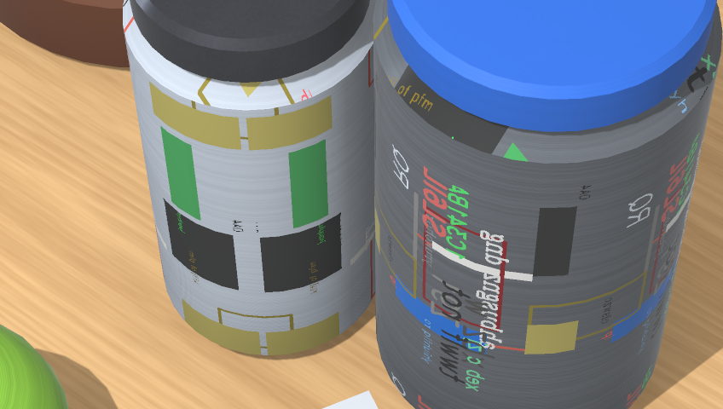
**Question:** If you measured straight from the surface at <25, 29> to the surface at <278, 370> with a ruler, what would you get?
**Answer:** 13.8 cm

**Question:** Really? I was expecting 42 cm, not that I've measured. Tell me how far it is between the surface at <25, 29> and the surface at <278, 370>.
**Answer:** 13.8 cm

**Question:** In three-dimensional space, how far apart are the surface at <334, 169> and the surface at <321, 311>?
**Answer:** 6 cm

